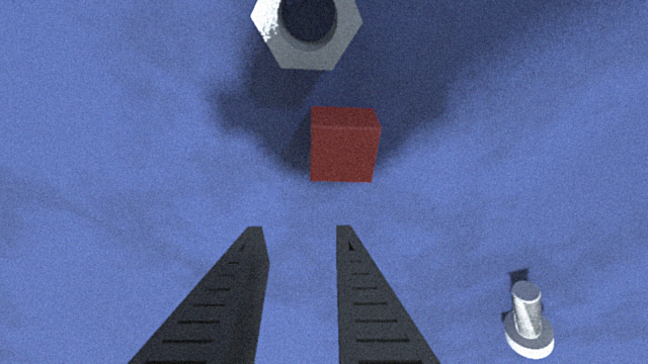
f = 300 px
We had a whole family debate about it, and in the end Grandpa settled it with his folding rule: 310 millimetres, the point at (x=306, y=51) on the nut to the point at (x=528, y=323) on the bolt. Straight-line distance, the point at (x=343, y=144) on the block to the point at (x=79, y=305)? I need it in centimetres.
31.7
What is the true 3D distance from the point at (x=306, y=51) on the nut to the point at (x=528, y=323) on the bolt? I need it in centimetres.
31
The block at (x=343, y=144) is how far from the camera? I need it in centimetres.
16.7
